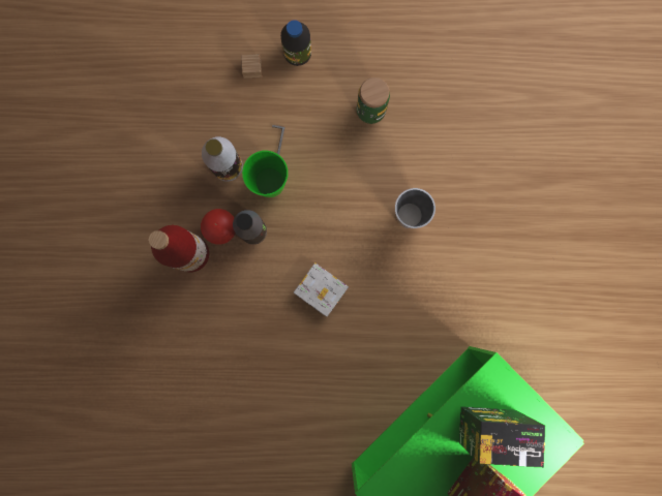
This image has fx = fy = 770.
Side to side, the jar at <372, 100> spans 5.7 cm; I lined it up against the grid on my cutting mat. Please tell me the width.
5.7 cm.
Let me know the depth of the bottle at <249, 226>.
Around 131.8 cm.
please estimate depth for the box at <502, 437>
Around 103.9 cm.
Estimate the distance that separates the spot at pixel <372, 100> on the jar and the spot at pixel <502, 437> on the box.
Around 63.3 cm.
